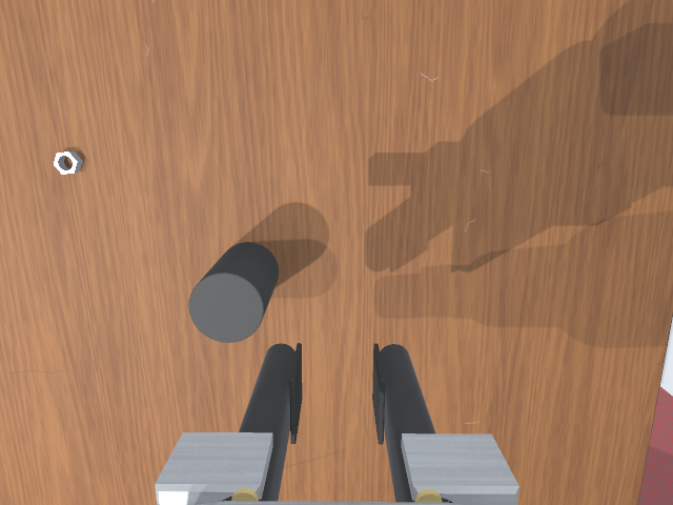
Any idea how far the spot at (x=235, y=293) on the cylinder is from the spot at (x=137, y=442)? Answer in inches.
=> Taking depth into account, the spot at (x=235, y=293) on the cylinder and the spot at (x=137, y=442) are 5.4 inches apart.
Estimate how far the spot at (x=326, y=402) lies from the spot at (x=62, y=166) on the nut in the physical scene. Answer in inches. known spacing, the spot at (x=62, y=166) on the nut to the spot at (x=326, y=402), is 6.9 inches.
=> The 3D distance between the spot at (x=62, y=166) on the nut and the spot at (x=326, y=402) comes to 6.9 inches.
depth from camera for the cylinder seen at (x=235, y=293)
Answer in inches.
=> The distance between the lens and the cylinder seen at (x=235, y=293) is 7.2 inches.
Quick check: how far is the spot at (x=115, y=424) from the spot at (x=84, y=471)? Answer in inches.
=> In the real scene, the spot at (x=115, y=424) and the spot at (x=84, y=471) are separated by 1.5 inches, point to point.
